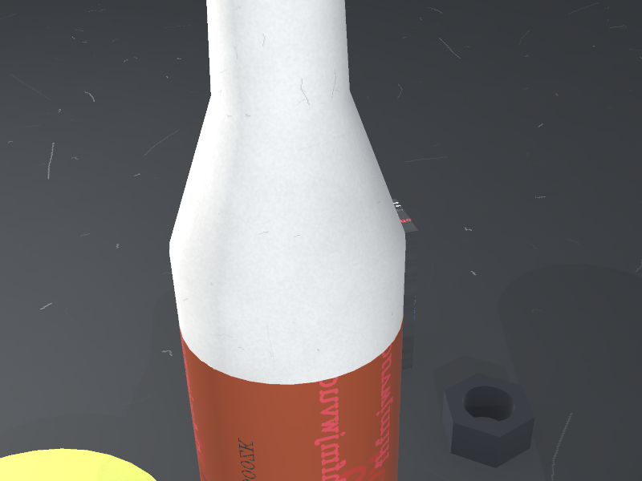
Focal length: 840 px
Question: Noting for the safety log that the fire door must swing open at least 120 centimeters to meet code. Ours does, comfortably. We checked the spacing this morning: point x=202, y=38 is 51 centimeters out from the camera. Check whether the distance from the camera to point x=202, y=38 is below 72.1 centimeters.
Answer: Yes.

